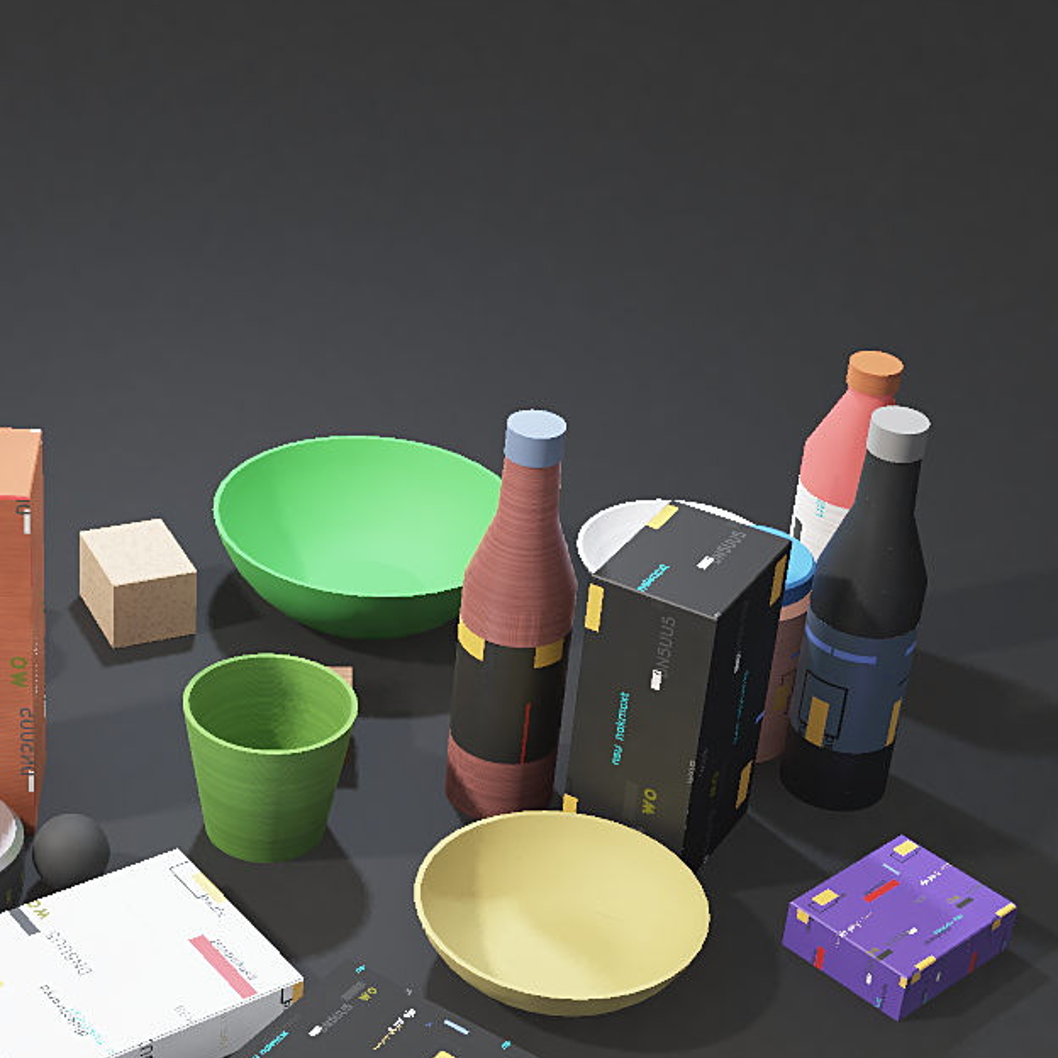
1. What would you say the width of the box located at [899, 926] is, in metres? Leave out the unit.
0.08
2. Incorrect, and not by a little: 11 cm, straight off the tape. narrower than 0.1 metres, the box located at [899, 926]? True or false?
false
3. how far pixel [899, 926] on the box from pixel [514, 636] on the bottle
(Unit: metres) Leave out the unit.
0.32
